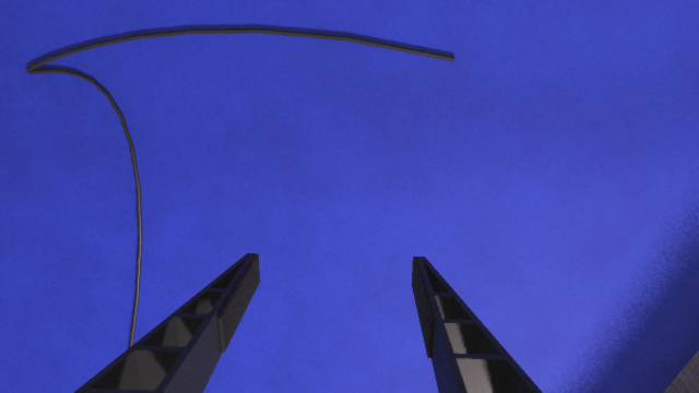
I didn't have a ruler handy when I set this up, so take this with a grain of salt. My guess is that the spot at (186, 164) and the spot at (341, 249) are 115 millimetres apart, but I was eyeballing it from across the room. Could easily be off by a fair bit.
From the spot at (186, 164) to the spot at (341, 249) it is 155 millimetres.
